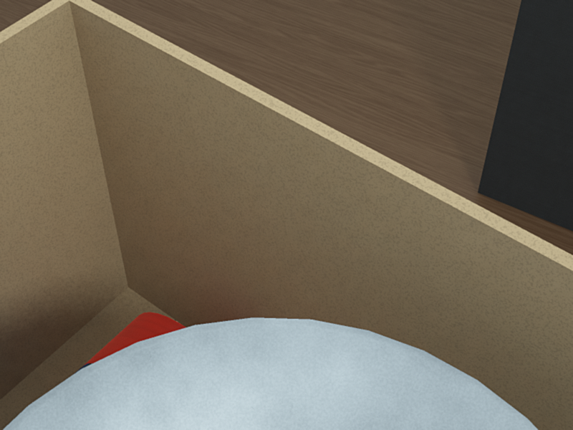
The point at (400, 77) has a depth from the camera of 217 centimetres.
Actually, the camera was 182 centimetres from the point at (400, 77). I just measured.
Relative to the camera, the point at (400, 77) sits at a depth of 182 centimetres.
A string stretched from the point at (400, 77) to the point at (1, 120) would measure 152 centimetres.
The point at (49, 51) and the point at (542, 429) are 23 centimetres apart.
